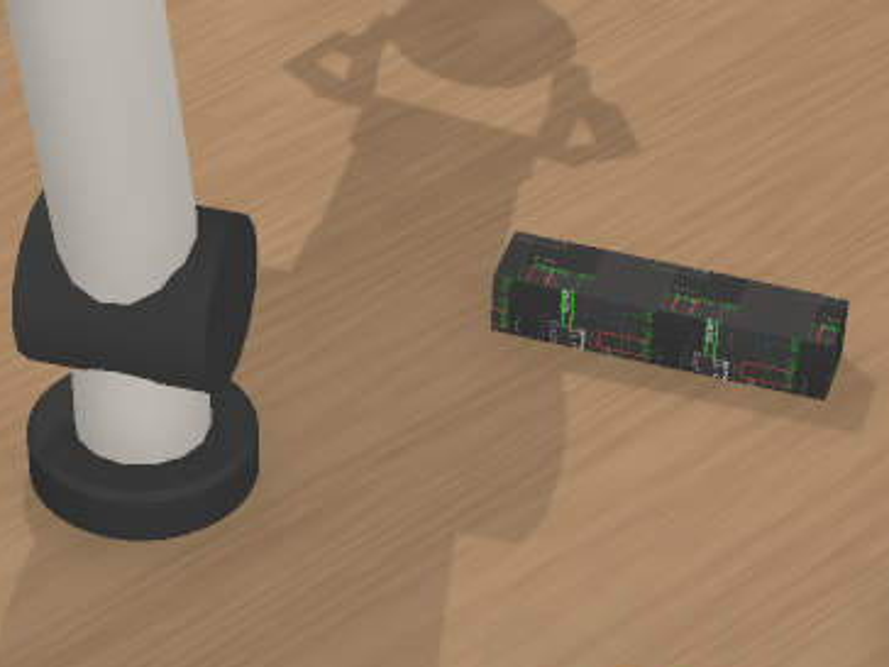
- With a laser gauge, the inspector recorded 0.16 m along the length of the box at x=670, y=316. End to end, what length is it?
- 0.16 m
